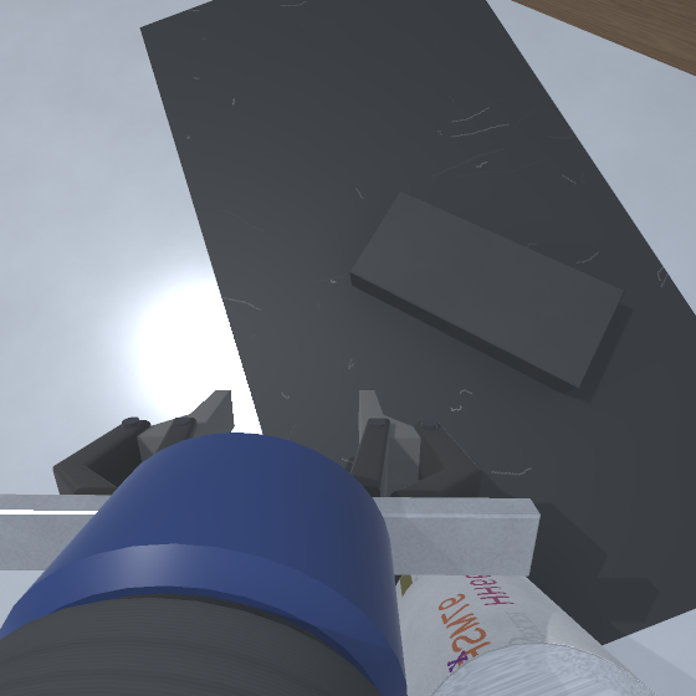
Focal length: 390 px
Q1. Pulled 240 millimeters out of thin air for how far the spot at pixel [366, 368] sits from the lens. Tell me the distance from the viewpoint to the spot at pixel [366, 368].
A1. I'd estimate 224 millimeters.

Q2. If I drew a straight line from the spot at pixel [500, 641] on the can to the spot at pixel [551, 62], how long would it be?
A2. I get 335 millimeters.

